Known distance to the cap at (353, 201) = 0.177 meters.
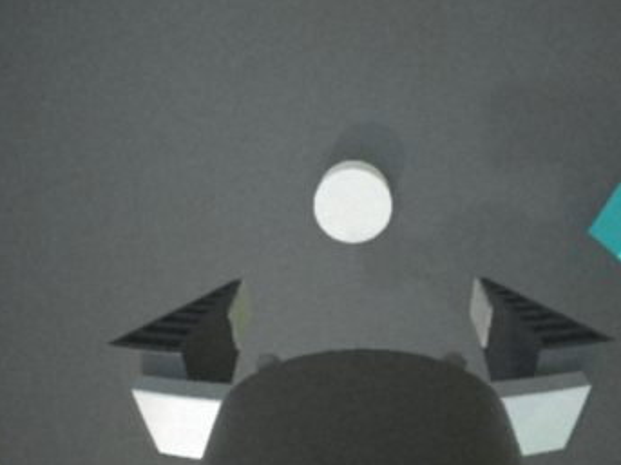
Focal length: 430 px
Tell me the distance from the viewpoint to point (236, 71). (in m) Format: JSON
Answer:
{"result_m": 0.178}
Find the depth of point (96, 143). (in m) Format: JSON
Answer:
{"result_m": 0.2}
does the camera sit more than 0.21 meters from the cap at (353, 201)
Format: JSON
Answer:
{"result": false}
